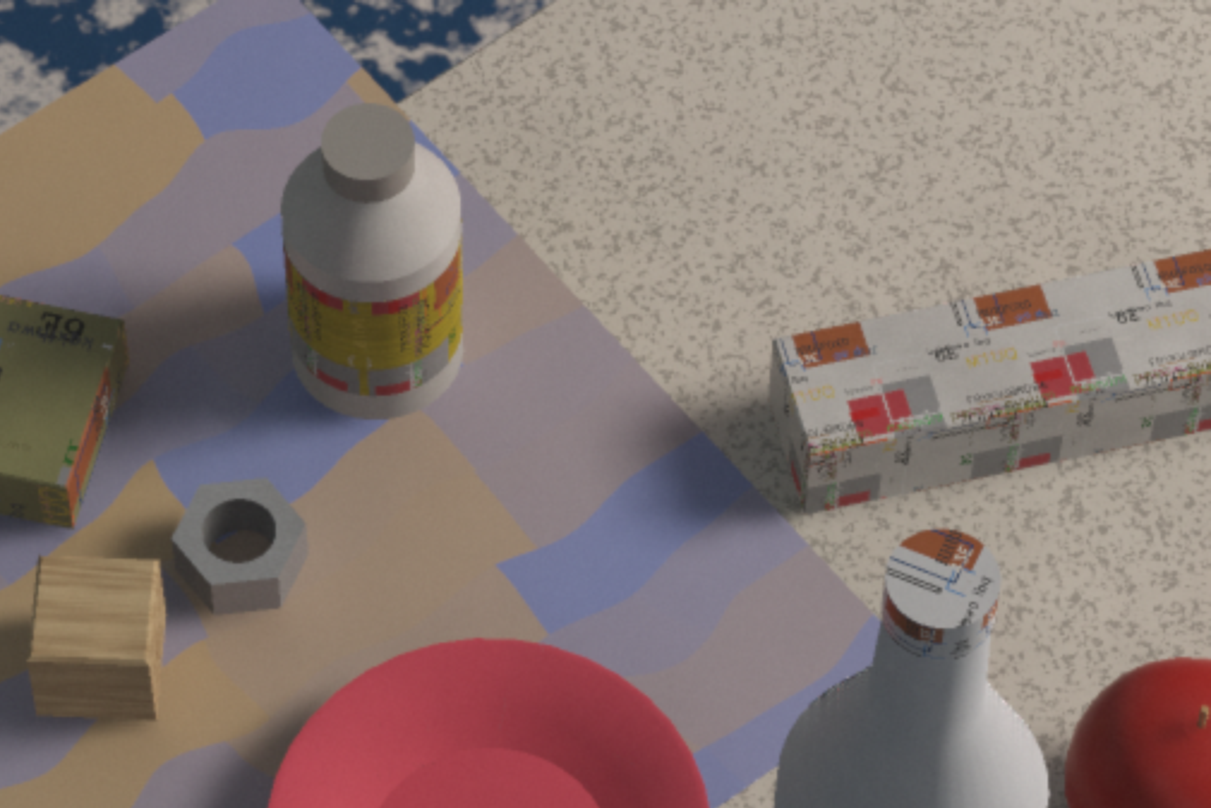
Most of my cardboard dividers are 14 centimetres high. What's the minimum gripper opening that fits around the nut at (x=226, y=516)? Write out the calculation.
Depth ≈ 160.3 cm
Edges: (173, 553), (304, 539)
Size in the image = √((304 − 173)² + (553 − 539)²) = 132 px
Focal length ≈ 4890 px
True size = depth × size in the image / focal length = 160.3 × 132 / 4890 = 4.3 cm
